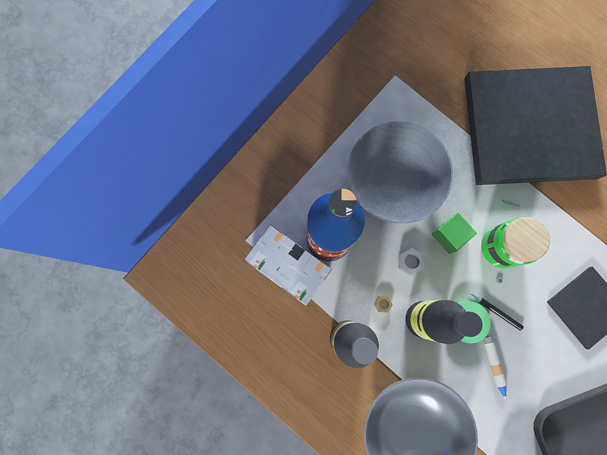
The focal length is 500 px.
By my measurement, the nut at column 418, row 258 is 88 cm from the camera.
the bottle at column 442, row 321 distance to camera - 69.5 cm
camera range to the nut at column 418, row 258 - 88 cm
